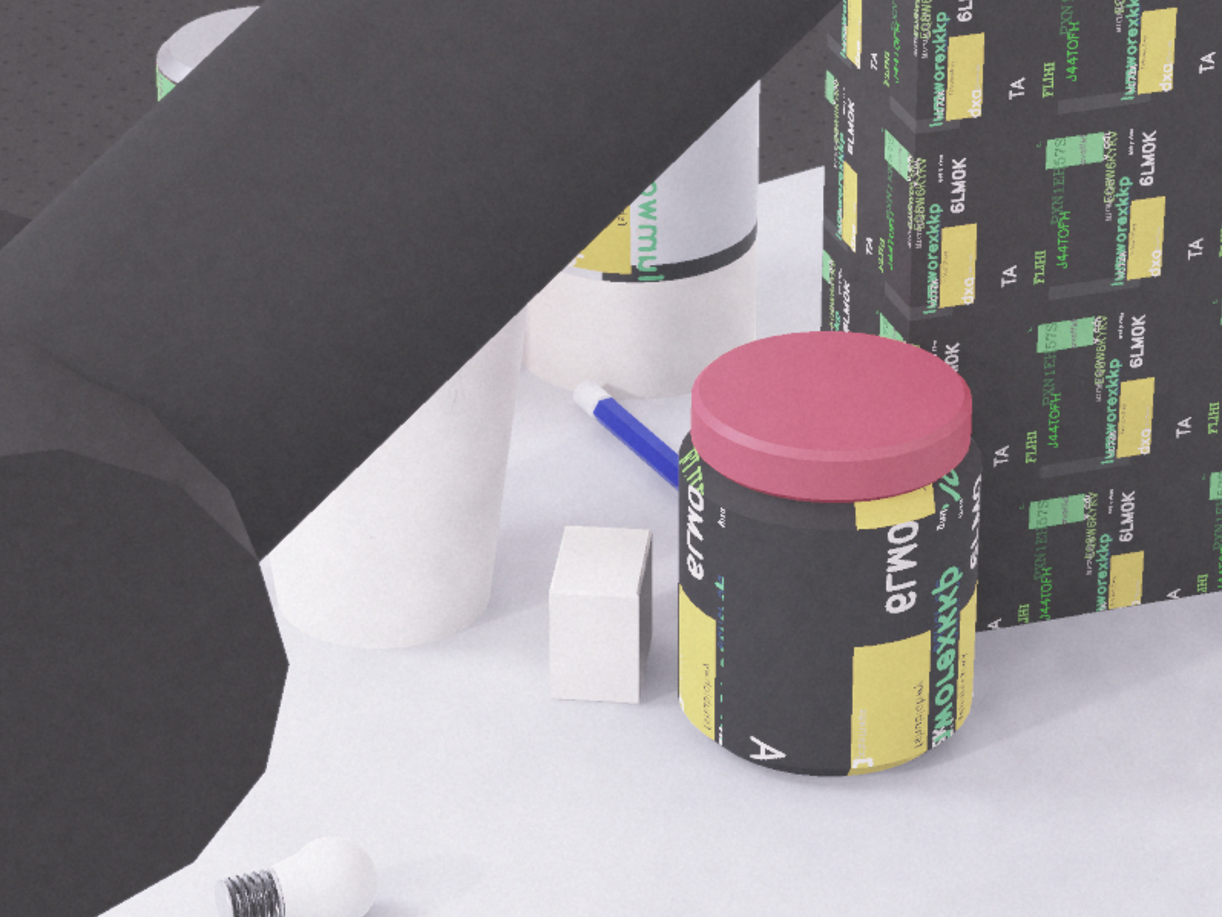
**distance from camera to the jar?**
1067 mm

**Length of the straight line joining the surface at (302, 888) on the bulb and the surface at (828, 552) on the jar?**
159 mm

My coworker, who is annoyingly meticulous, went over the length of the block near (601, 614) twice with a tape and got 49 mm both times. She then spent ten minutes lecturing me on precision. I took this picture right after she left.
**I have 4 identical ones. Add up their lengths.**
196 mm

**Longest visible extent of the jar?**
118 mm

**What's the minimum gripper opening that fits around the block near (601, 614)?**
27 mm

